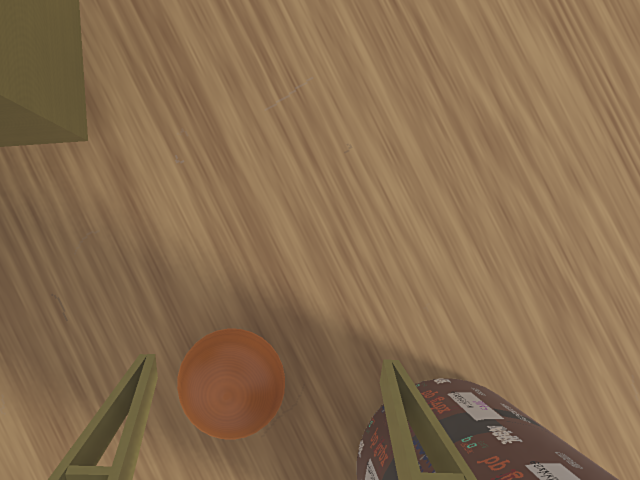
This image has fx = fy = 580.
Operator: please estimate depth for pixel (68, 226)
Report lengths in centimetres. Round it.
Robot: 21 cm
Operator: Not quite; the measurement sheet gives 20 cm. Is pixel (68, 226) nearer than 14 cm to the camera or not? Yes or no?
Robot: No
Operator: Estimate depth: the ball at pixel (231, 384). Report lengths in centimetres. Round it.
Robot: 17 cm
